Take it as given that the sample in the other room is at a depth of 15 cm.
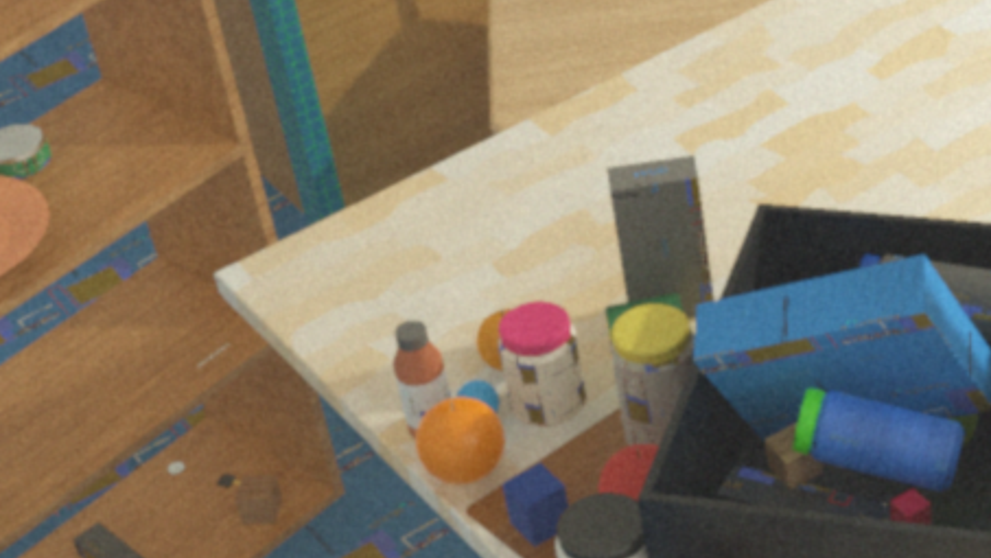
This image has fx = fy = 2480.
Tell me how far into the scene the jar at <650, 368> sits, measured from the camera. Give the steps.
Real size ≈ 12.8 cm
Opposite edges: (653, 305), (653, 443)
Apparent size = 443 - 305 = 138 px
Depth = focal length * real size / apparent size = 2480 * 12.8 / 138 = 230.0 cm
